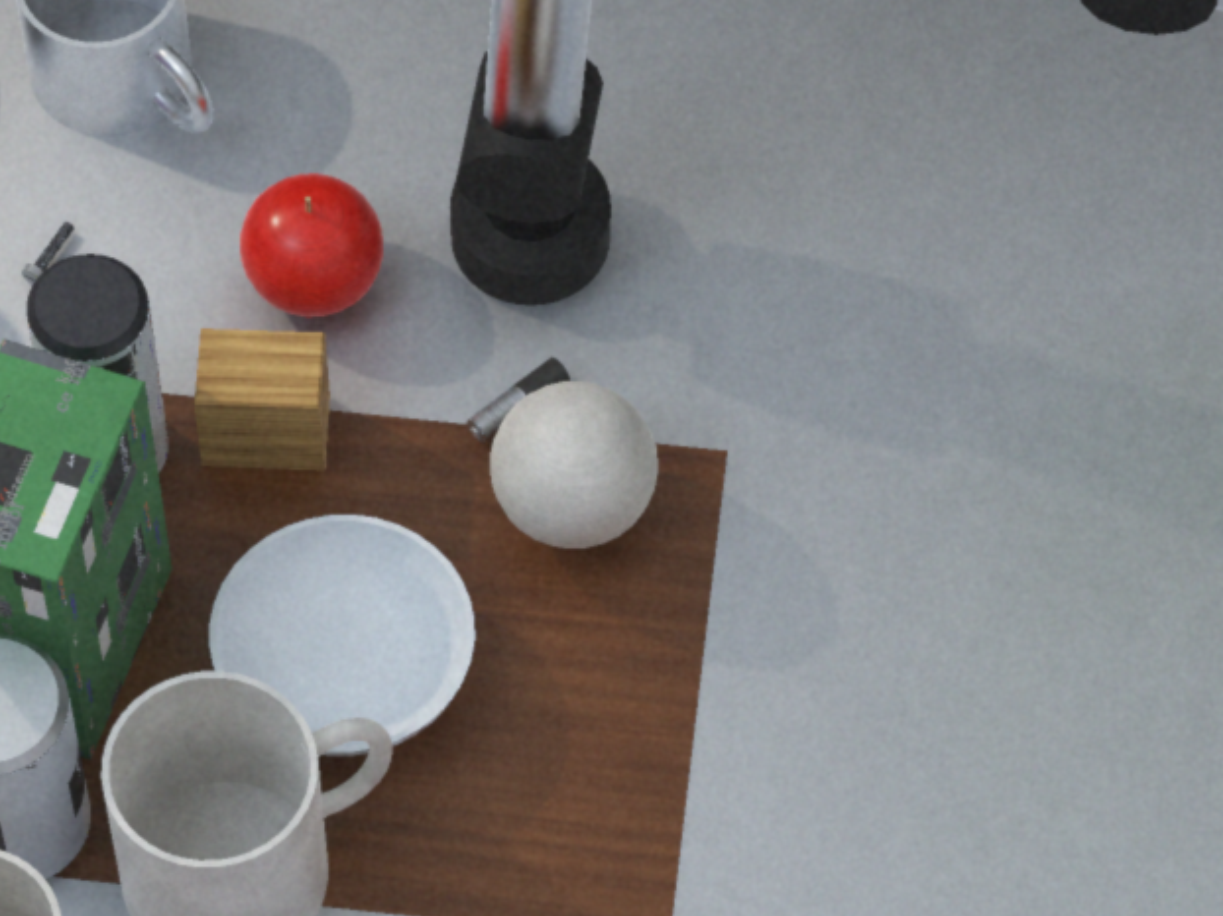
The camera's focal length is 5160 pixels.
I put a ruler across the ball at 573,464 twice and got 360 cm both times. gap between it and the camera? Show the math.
360 cm can't be right, so I'll go by the picture.
True size ≈ 7.3 cm
Endpoints: (490, 464), (655, 464)
Size in pixels = 655 - 490 = 165 px
Depth = focal length · true size / size in pixels = 5160 · 7.3 / 165 = 228.3 cm
